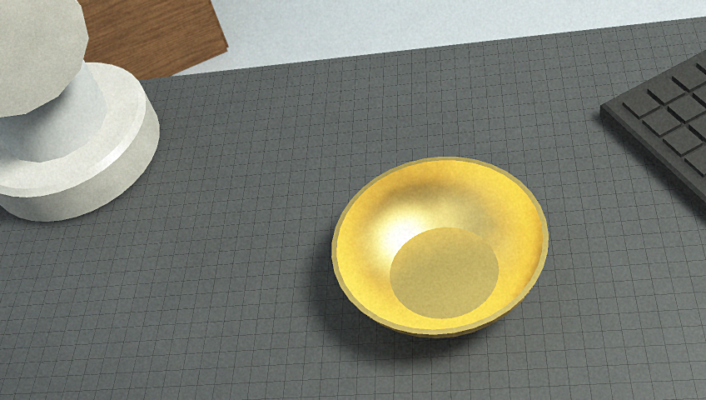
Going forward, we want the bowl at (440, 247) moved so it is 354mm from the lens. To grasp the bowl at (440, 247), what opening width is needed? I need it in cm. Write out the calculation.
Depth ≈ 47.4 cm
Edges: (332, 247), (547, 247)
Size in the image = 547 − 332 = 215 px
Focal length ≈ 860 px
True size = depth × size in the image / focal length = 47.4 × 215 / 860 = 11.8 cm
